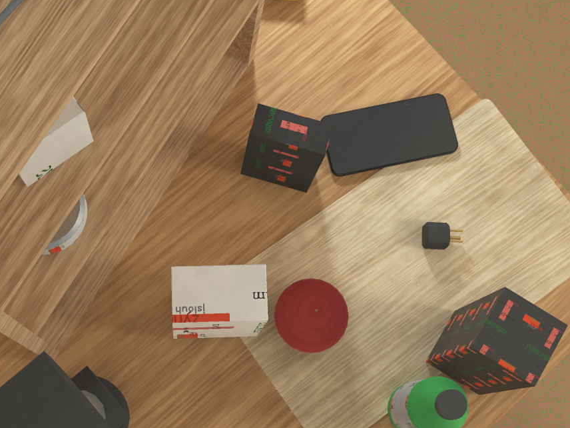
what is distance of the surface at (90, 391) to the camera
I'd say 1.047 meters.
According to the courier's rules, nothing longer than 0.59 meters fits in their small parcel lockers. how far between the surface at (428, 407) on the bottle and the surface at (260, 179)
It's about 0.35 meters.
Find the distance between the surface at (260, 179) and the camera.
It's about 1.249 meters away.
